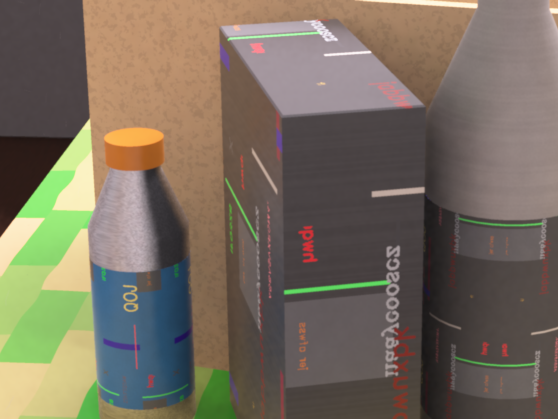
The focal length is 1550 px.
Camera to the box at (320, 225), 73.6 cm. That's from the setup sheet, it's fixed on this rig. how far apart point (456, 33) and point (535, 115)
~12.3 cm.

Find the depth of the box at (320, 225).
73.6 cm.

